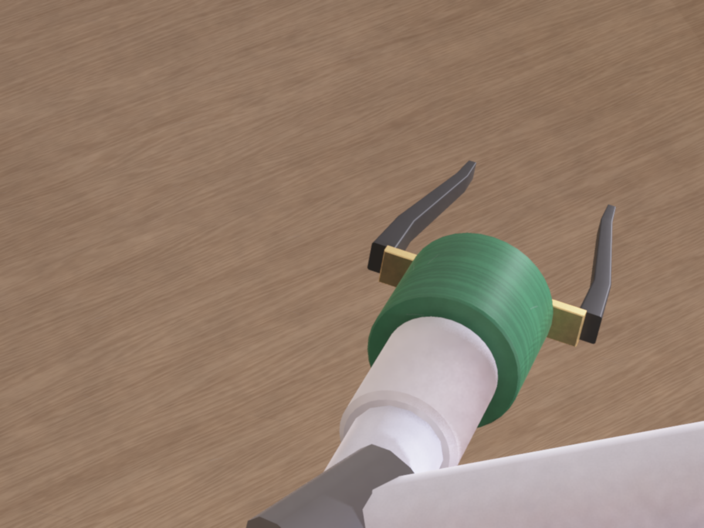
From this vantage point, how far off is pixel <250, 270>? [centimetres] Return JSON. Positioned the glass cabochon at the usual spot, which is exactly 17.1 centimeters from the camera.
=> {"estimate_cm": 284.5}
